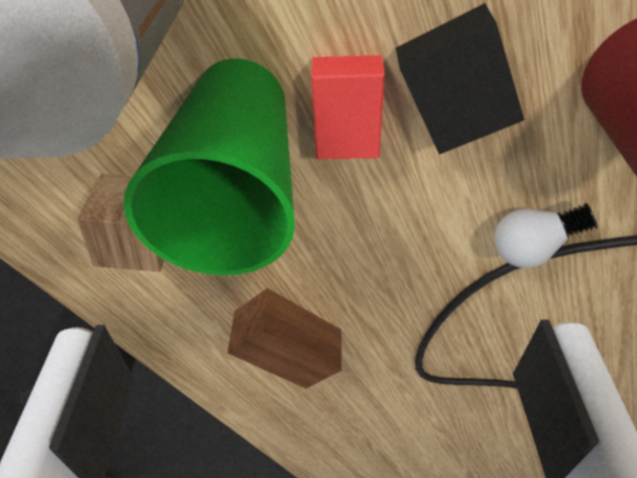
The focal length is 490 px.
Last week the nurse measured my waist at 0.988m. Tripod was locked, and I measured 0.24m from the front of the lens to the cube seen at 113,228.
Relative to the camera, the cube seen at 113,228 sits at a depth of 0.24m.
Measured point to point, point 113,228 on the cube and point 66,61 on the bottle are 0.143m apart.
